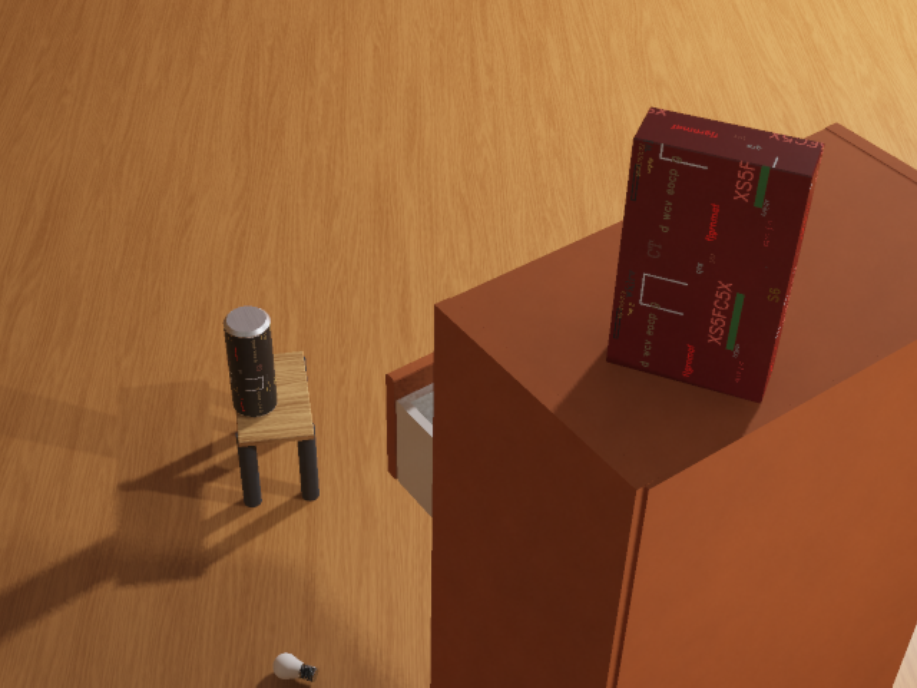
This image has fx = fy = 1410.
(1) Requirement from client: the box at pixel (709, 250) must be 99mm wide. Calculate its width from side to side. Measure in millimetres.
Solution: About 102mm
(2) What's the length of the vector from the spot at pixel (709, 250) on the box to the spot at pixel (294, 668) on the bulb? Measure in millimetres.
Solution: About 846mm
